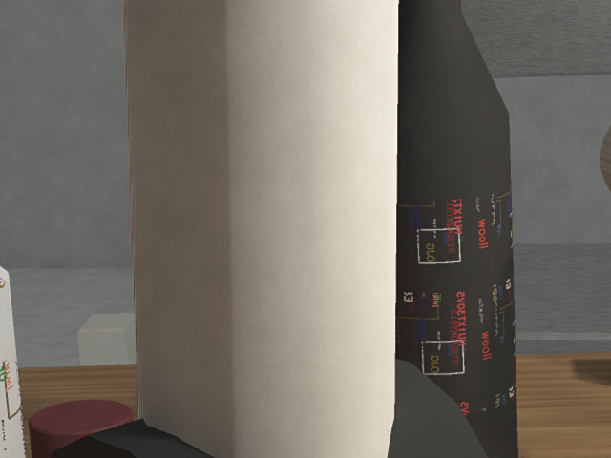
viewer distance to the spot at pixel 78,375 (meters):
1.04
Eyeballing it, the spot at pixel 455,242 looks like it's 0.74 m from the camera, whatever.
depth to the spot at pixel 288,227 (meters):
0.44
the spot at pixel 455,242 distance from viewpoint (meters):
0.79
